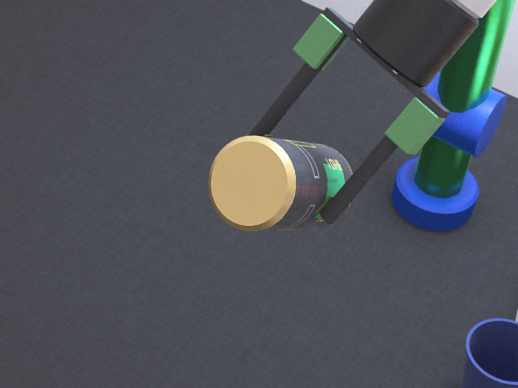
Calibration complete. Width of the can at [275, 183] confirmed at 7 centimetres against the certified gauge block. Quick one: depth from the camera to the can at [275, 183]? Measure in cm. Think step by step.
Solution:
Actual span ≈ 7.0 cm (from the question)
Edge pixels: (273, 230), (285, 139)
Apparent span = √((285 − 273)² + (230 − 139)²) = 92 px
Focal length ≈ 1160 px
Depth = focal length × actual span ÷ apparent span = 1160 × 7.0 ÷ 92 = 88.3 cm
